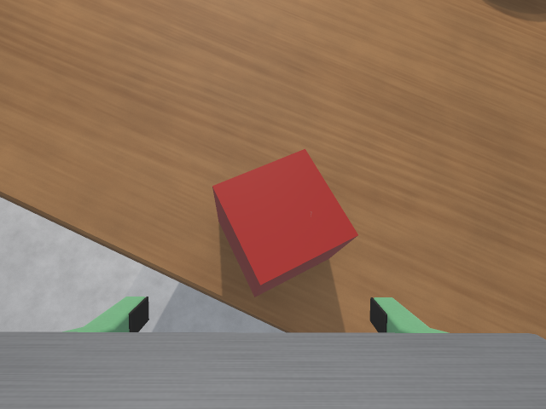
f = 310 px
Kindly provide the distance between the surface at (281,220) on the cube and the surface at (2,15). 0.325 m
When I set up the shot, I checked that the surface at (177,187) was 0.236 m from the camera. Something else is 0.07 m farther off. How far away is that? 0.306 m
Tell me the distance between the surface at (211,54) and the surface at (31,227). 1.053 m
